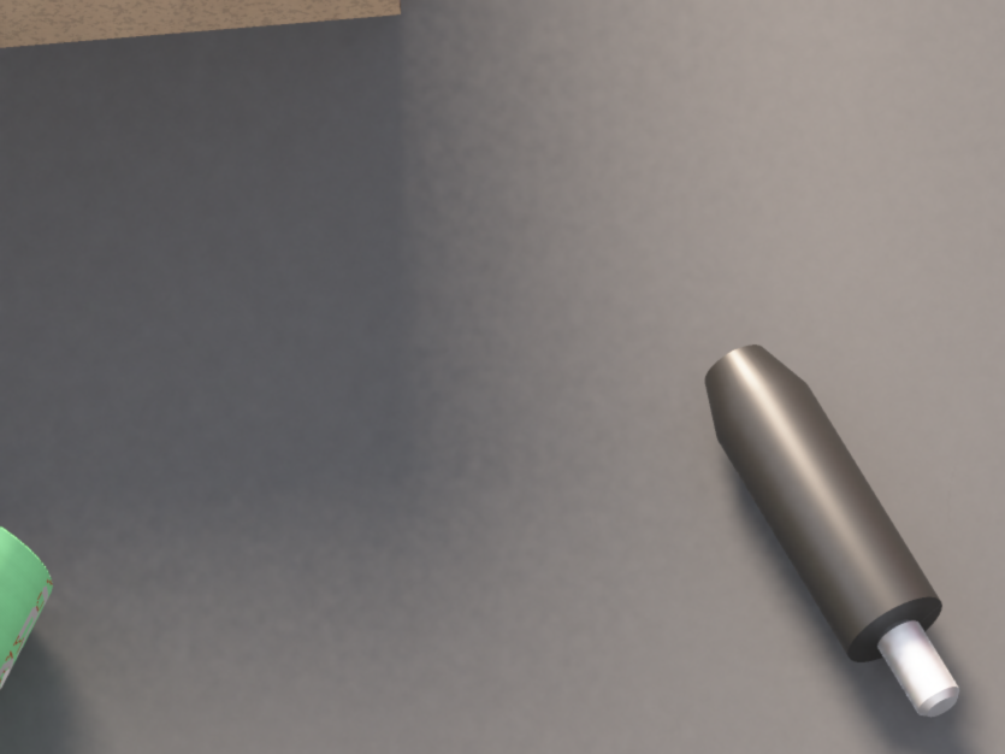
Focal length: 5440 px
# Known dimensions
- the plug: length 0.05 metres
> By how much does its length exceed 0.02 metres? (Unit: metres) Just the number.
0.03
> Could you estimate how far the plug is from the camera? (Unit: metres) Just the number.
0.62
